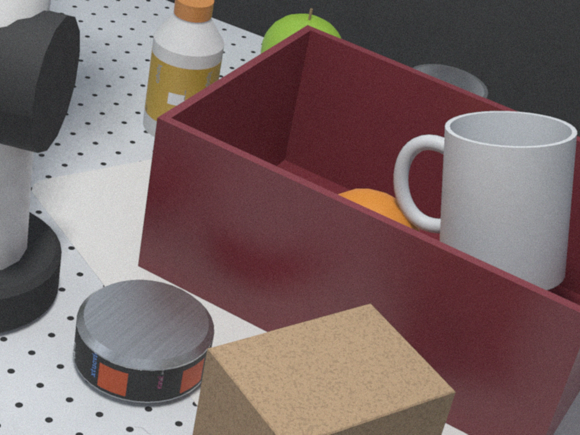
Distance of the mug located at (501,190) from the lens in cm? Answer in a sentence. Its depth is about 76.6 cm.
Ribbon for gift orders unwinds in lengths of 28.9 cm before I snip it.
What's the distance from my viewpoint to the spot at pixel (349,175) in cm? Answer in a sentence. The spot at pixel (349,175) sits about 99.6 cm away.
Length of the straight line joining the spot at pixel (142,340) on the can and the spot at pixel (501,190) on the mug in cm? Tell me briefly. 23.5 cm
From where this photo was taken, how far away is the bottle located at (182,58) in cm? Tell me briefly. Roughly 97.7 cm from the viewpoint.
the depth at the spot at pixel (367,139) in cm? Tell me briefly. Somewhere near 97.3 cm.
